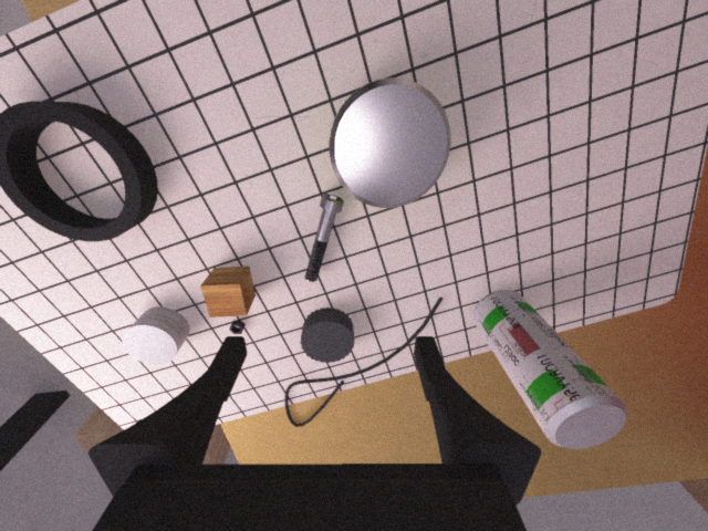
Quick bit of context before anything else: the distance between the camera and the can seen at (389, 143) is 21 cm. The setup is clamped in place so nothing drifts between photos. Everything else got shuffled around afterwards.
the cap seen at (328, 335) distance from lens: 30 cm
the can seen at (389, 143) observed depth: 21 cm
